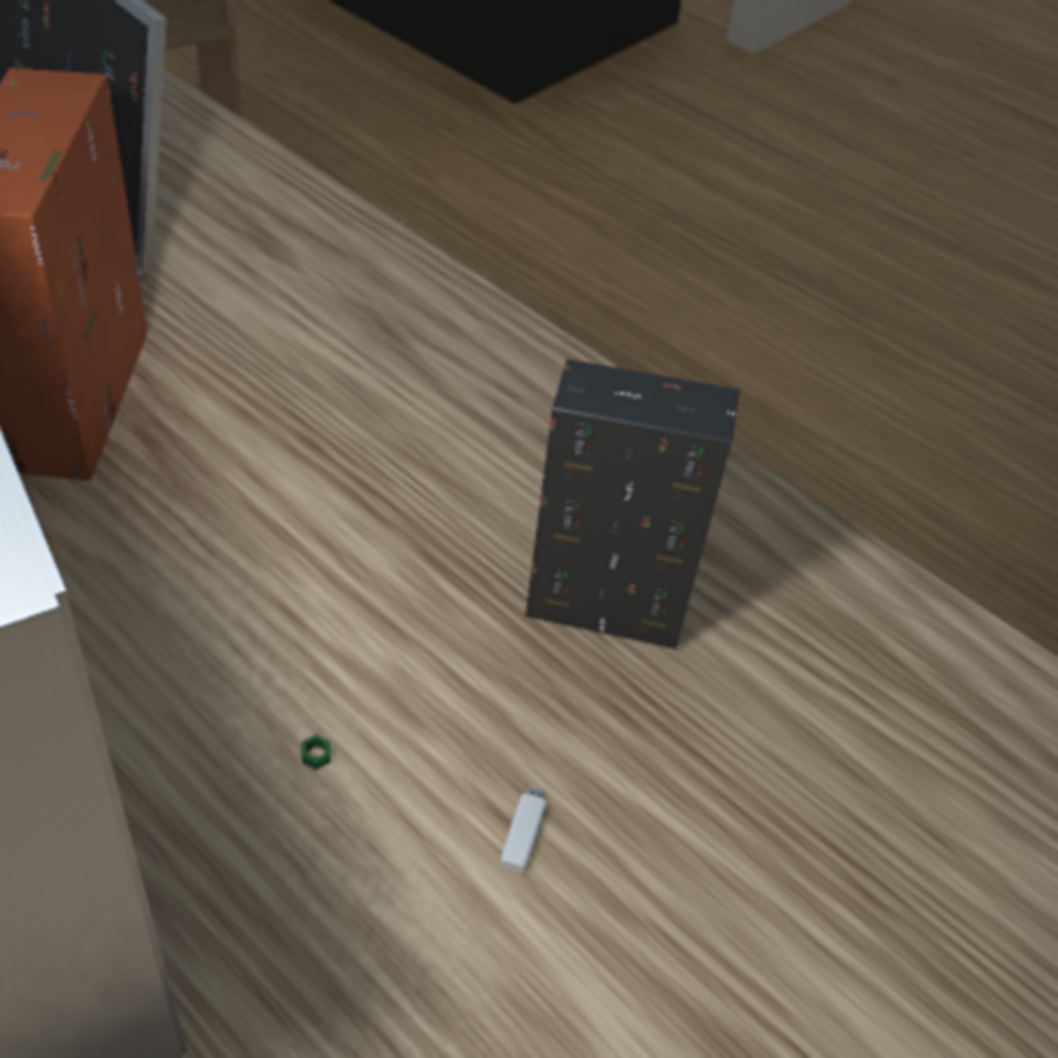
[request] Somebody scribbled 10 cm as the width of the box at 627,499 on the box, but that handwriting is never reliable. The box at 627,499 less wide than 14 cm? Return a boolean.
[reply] true
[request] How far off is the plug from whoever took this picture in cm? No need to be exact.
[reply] 71 cm
